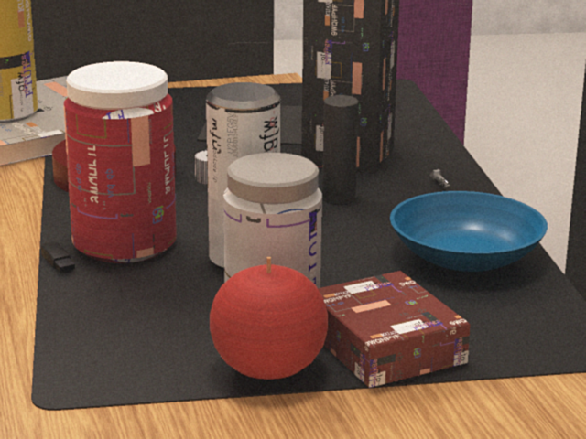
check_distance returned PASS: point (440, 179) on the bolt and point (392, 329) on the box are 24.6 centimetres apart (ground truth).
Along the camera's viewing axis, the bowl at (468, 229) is 79.2 centimetres out.
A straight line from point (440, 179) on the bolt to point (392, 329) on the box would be 24.6 centimetres long.
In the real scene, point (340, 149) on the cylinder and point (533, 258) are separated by 14 centimetres, point to point.
